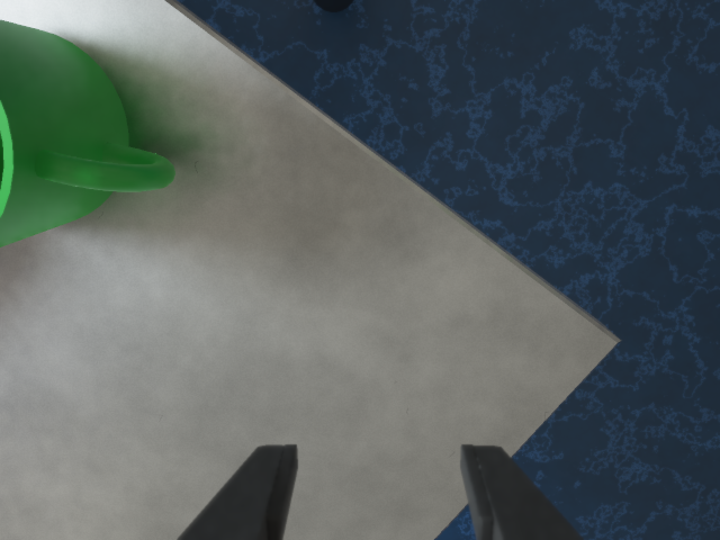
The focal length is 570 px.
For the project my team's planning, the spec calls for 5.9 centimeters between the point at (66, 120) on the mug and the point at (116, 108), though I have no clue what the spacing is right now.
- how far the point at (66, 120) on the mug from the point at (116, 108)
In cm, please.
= 4.7
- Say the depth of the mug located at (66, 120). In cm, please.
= 21.3
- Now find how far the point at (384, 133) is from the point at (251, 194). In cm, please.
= 89.7
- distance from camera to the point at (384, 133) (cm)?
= 113.4
